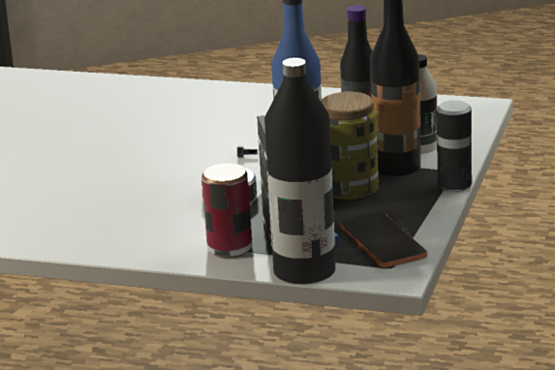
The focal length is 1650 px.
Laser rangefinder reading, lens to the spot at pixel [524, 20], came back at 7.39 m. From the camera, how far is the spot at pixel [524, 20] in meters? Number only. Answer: 7.39
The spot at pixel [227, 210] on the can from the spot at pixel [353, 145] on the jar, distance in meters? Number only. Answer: 0.34
